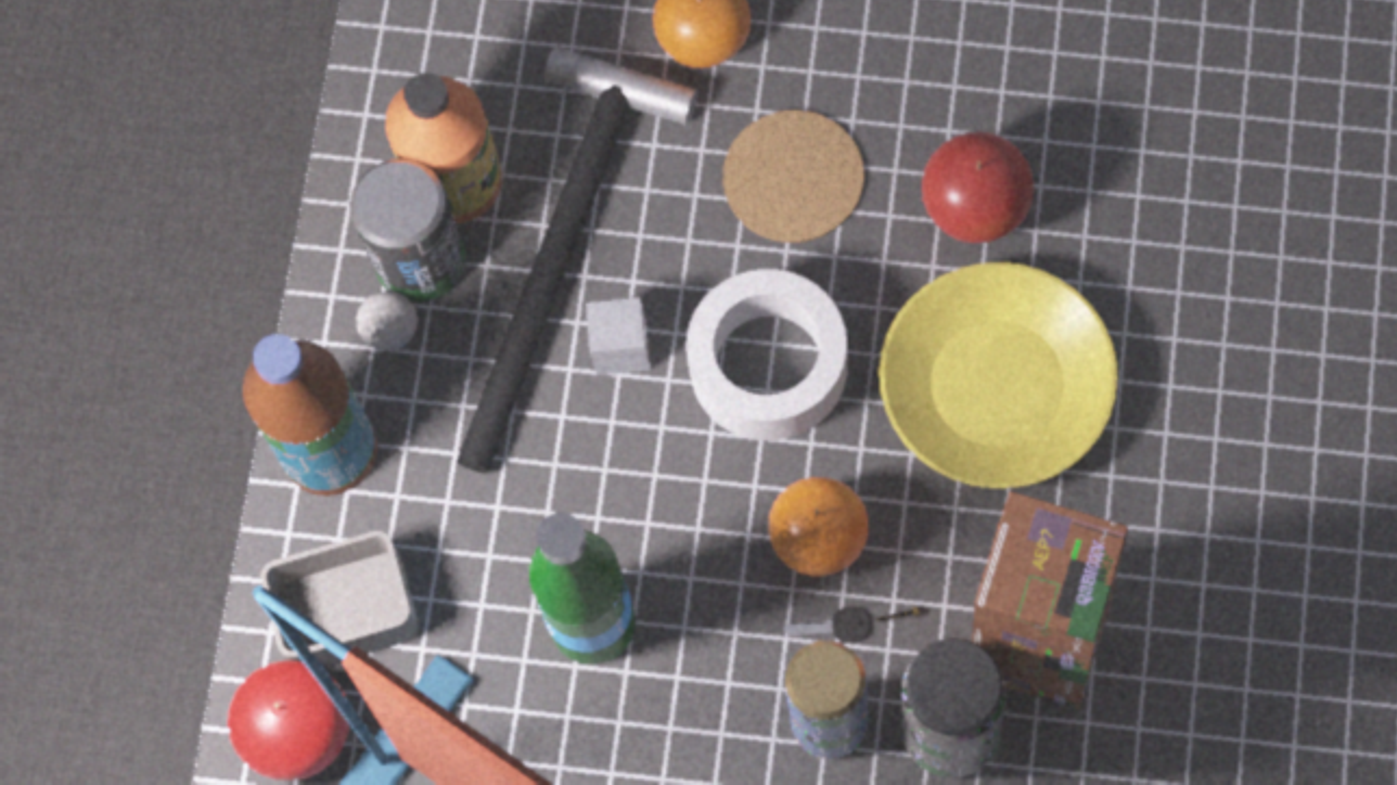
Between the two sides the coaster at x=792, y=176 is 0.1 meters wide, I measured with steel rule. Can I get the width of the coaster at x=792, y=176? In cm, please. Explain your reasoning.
Real span = 10.0 cm (from the question)
There's nothing to calculate: the width is 10.0 cm.
